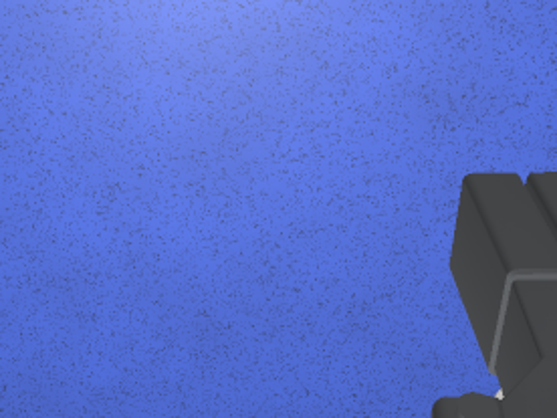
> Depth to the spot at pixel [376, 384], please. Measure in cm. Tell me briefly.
I'd estimate 66 centimeters.
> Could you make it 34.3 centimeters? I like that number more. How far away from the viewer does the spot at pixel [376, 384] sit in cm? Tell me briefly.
66 centimeters from the camera.
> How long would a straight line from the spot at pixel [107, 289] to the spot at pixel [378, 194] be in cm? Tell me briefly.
roughly 19.2 centimeters
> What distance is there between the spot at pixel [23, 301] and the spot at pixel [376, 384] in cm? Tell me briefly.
They're about 25.5 centimeters apart.
